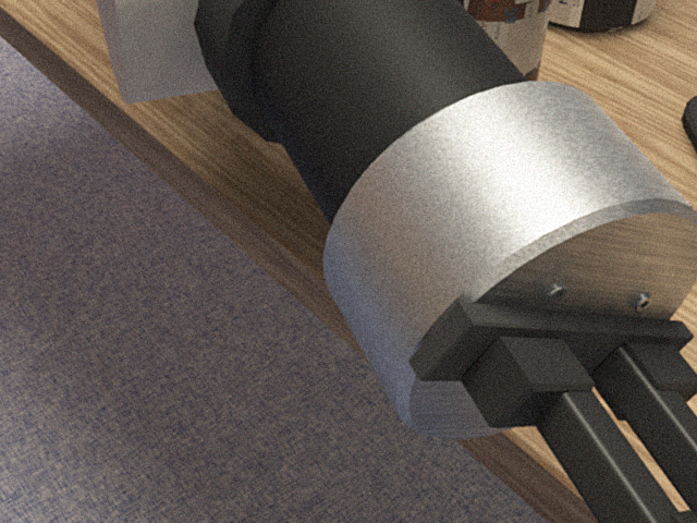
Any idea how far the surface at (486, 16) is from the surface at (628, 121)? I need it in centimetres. 11.3 cm
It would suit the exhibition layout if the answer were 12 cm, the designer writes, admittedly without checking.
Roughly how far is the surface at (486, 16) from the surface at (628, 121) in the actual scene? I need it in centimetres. 11.3 cm
